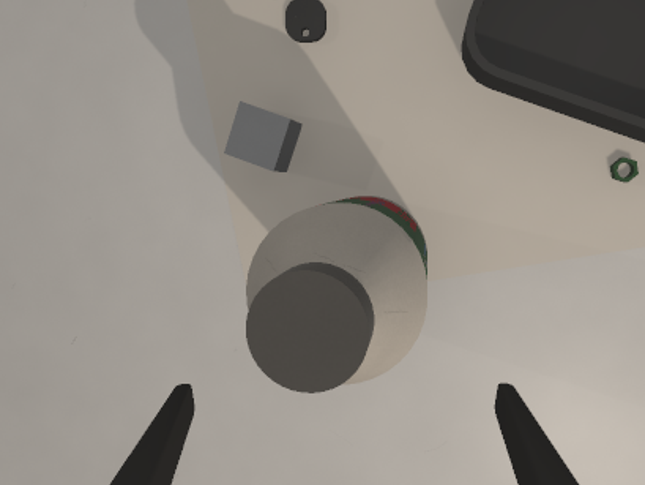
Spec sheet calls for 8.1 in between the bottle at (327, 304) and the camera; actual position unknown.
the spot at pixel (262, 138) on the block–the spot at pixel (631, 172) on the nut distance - 6.3 in
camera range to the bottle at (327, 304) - 5.1 in
